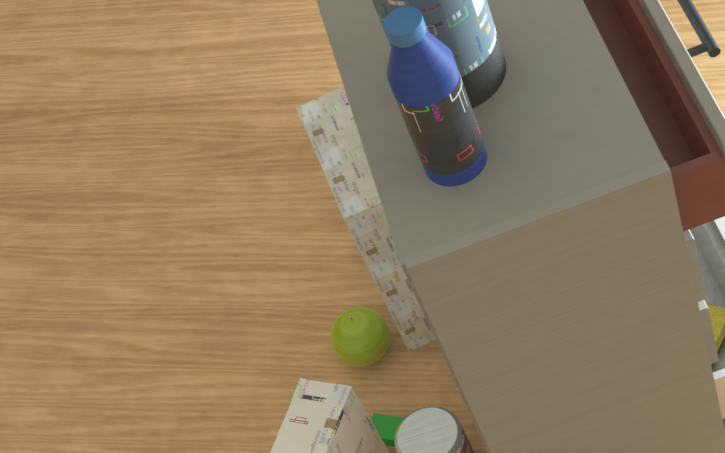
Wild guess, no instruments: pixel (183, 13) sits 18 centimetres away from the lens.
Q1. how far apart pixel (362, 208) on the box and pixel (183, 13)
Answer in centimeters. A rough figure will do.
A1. 82 centimetres

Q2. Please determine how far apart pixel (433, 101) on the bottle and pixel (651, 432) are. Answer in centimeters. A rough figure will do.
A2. 48 centimetres

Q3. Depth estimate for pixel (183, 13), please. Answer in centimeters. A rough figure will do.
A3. 229 centimetres

